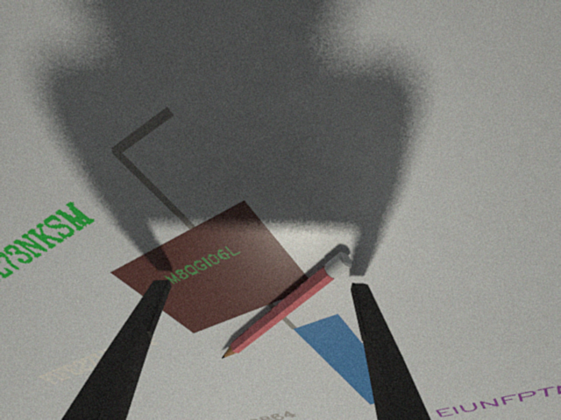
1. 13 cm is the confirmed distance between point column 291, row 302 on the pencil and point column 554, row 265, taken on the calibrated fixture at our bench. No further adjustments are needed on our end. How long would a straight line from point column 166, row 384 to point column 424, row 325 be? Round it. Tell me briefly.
Straight line: 19 cm.
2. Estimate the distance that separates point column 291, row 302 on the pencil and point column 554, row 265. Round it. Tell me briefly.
13 cm
